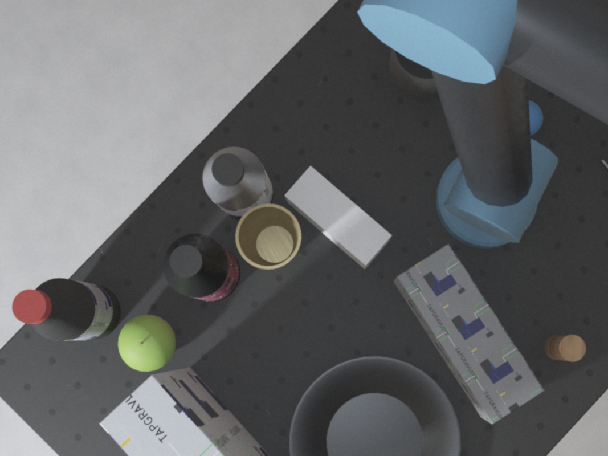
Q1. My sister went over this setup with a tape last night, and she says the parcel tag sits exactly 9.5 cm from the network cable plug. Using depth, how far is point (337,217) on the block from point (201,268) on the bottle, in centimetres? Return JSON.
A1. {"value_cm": 18.1}

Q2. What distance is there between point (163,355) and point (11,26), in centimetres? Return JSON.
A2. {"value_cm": 105.1}

